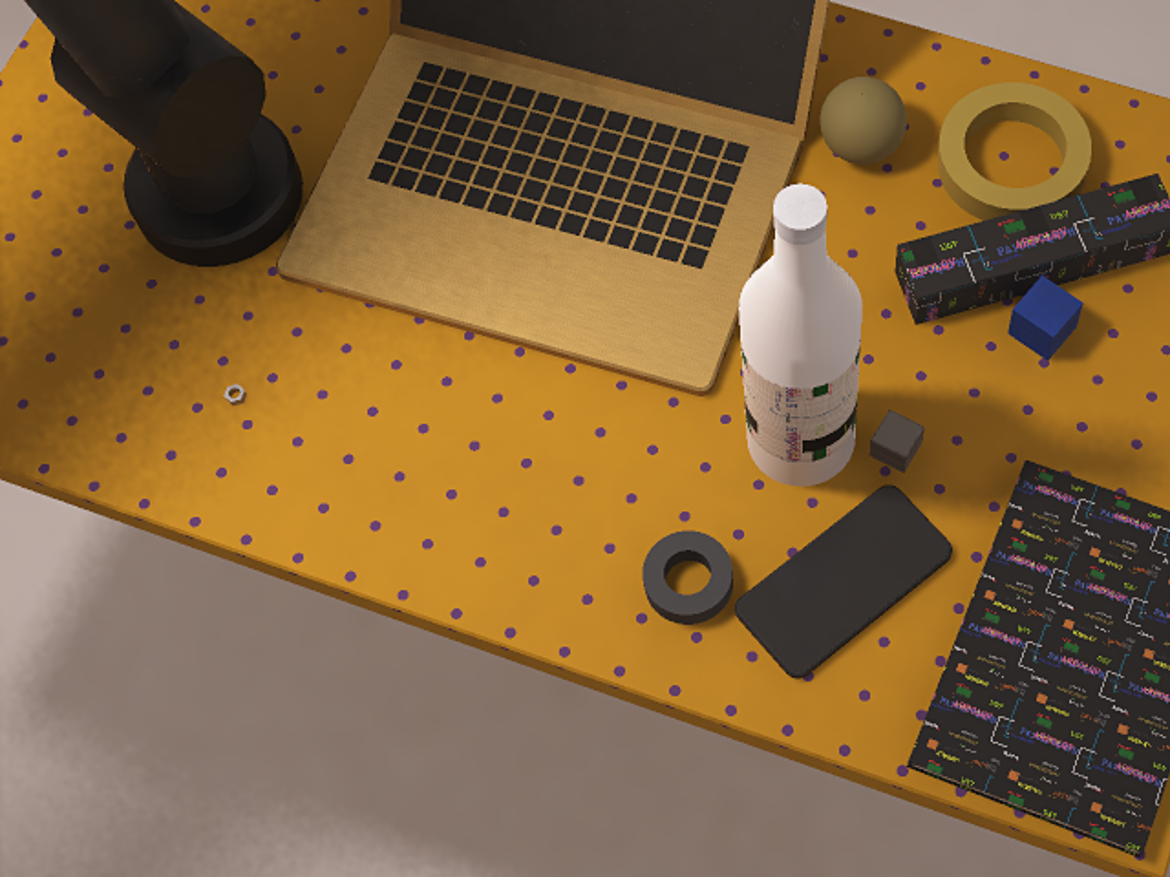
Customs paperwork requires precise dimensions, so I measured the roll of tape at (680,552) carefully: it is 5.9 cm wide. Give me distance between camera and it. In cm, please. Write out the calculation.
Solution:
Physical span = 5.9 cm (as stated)
Edges: (644, 577), (732, 577)
Span in the image = 732 - 644 = 88 px
Focal length ≈ 1920 px
Depth = focal length · physical span / span in the image = 1920 · 5.9 / 88 = 128.7 cm
